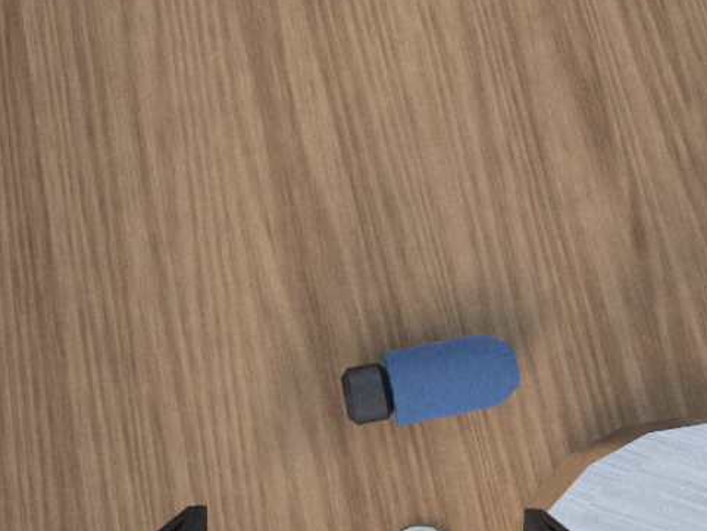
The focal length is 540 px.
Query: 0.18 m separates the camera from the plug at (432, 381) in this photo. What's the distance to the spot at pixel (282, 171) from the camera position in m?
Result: 0.217 m
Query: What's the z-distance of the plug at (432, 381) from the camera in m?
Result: 0.18 m
